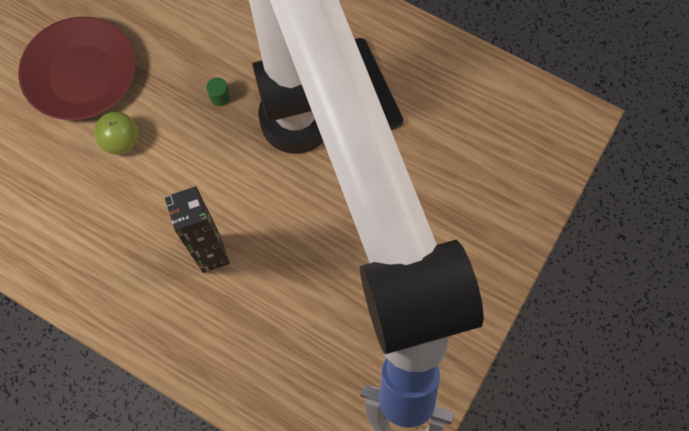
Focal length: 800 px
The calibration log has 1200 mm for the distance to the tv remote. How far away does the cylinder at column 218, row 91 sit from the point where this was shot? 1127 mm
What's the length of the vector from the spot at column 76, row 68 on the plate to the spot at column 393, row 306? 742 mm
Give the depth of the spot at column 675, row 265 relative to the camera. 1713 mm
